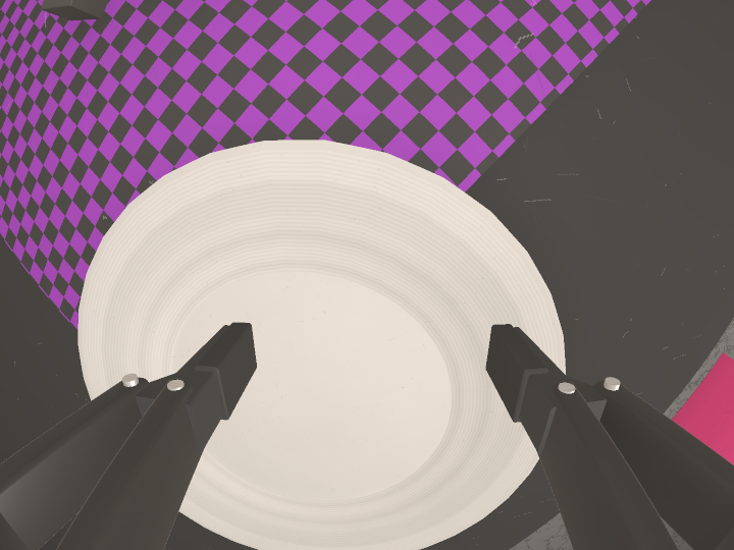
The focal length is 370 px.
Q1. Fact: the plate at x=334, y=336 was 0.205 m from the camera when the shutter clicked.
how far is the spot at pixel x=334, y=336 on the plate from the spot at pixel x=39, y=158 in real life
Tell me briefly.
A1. Straight line: 0.245 m.

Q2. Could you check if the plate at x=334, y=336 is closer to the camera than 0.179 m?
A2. nope

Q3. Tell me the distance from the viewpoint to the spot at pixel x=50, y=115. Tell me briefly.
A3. 0.169 m from the camera.

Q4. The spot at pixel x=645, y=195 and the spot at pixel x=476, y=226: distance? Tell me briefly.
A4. I get 0.13 m.

